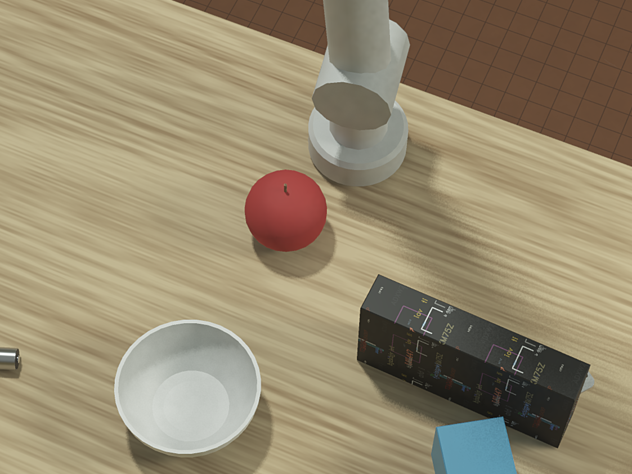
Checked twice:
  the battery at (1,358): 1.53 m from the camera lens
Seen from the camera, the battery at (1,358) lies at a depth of 1.53 m.
